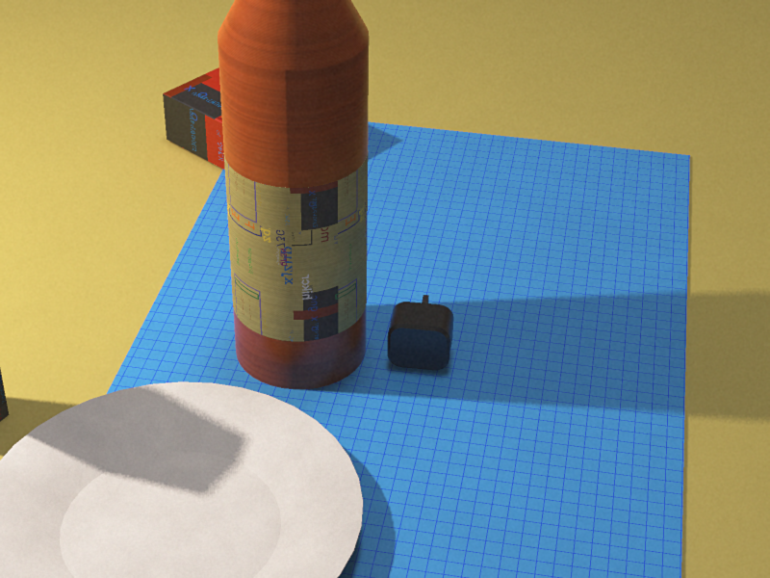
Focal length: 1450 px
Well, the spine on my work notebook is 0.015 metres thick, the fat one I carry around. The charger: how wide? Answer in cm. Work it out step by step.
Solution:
Distance from the camera ≈ 94.1 cm
Endpoints: (389, 328), (451, 334)
Size in the image = √((451 - 389)² + (334 - 328)²) = 62 px
Physical size = distance from the camera · size in the image / focal length = 94.1 · 62 / 1450 = 4.0 cm
